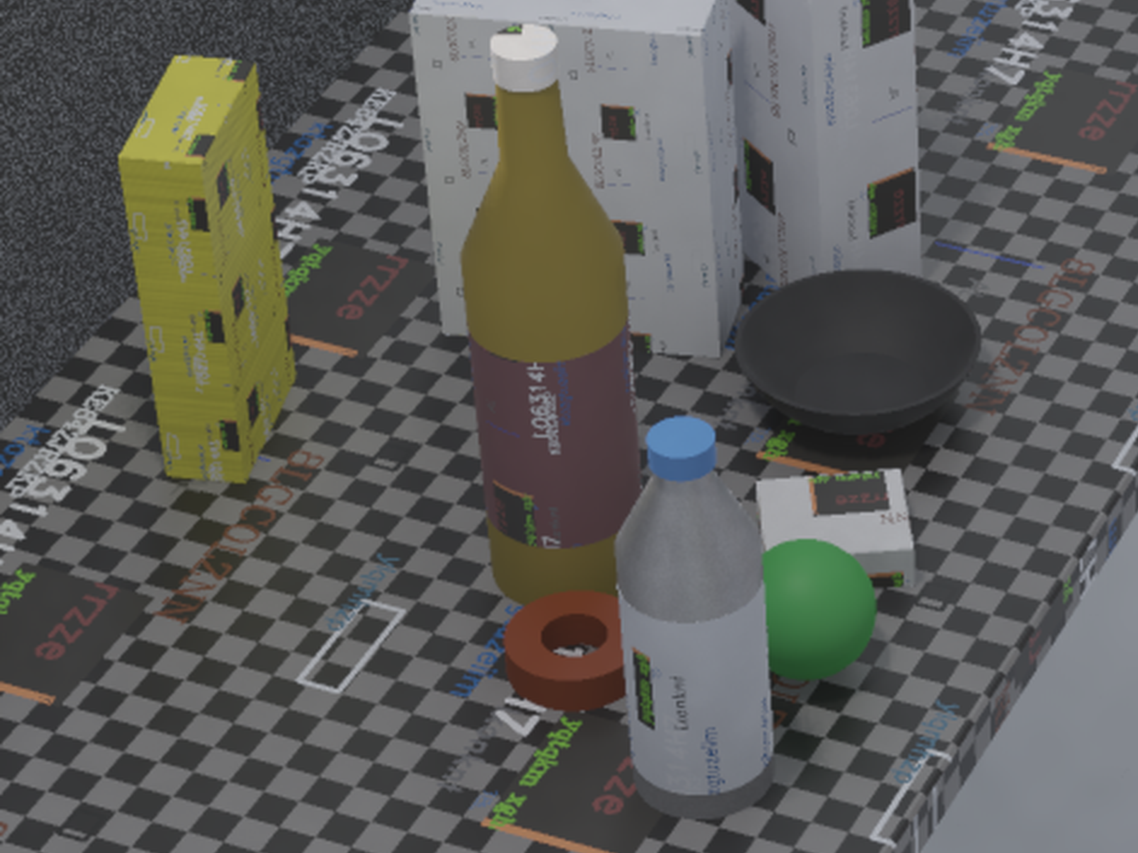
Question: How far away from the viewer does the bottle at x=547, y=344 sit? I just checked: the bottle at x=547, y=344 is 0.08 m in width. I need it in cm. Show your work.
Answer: Actual span = 8.0 cm (given)
Edge pixels: (466, 320), (627, 304)
Span in the image = √((627 − 466)² + (320 − 304)²) = 162 px
Focal length ≈ 4840 px
Depth = focal length × actual span / span in the image = 4840 × 8.0 / 162 = 239.0 cm
